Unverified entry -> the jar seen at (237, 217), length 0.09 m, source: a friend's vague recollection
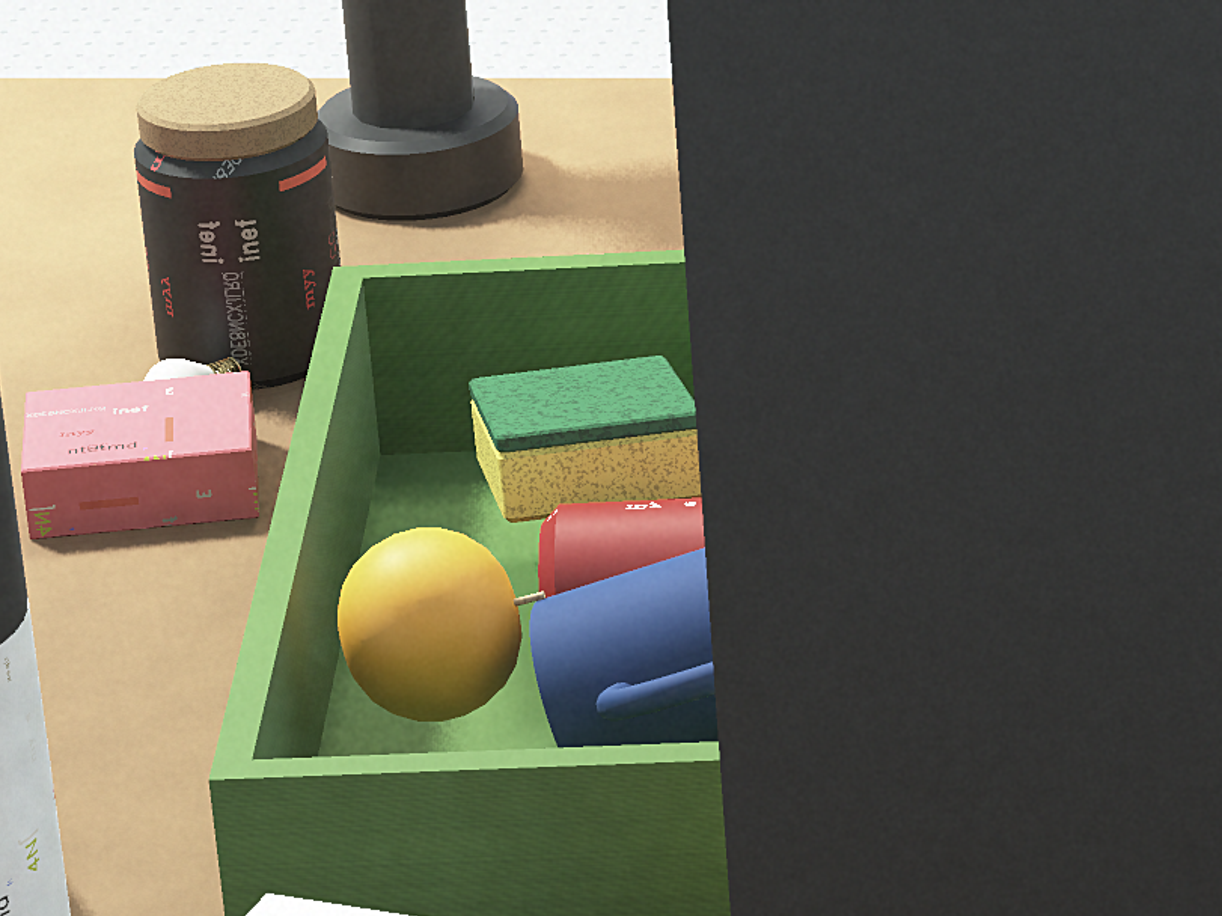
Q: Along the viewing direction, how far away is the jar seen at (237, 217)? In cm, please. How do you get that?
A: Physical size ~ 12.6 cm
Opposite edges: (222, 63), (256, 387)
Size in the image = sqrt((256 - 222)**2 + (387 - 63)**2) = 326 px
Focal length ~ 5420 px
Depth = focal length * physical size / size in the image = 5420 * 12.6 / 326 = 209.5 cm
